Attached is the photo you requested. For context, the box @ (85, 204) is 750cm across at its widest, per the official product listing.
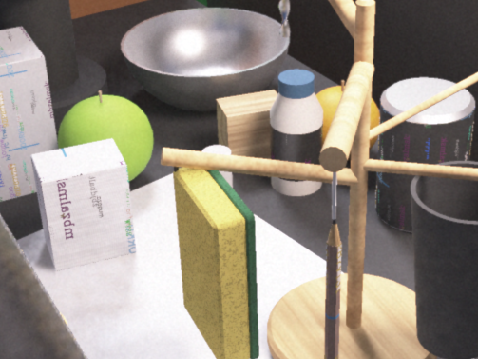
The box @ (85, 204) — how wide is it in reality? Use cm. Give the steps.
750cm can't be right, so I'll go by the picture.
Distance ≈ 75.0 cm
Edges: (41, 212), (129, 197)
Apparent size = √((129 - 41)² + (212 - 197)²) = 89 px
Focal length ≈ 980 px
Physical size = distance × apparent size / focal length = 75.0 × 89 / 980 = 6.8 cm
